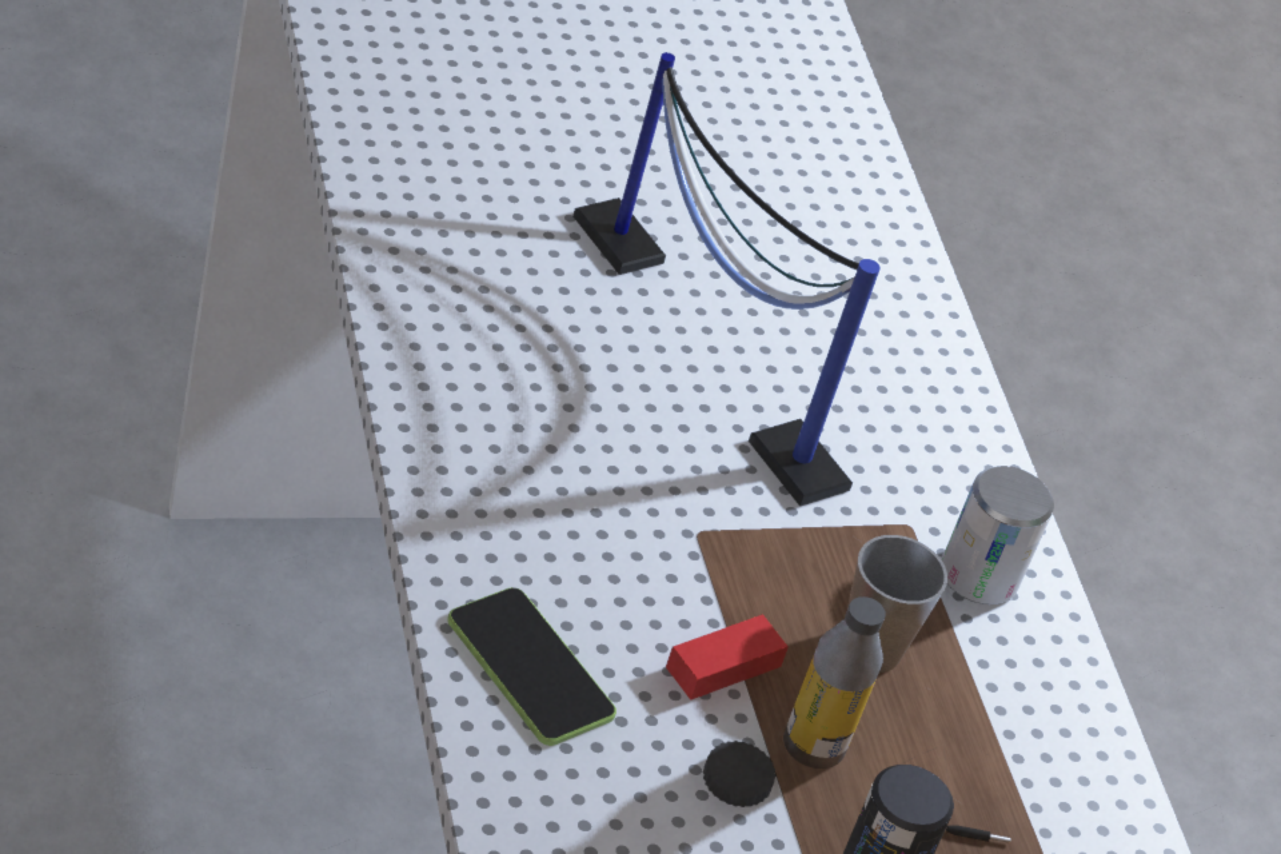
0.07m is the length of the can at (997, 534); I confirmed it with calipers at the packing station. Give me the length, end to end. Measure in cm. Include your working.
True span ≈ 7.0 cm (your figure)
Answer: 7.0 cm
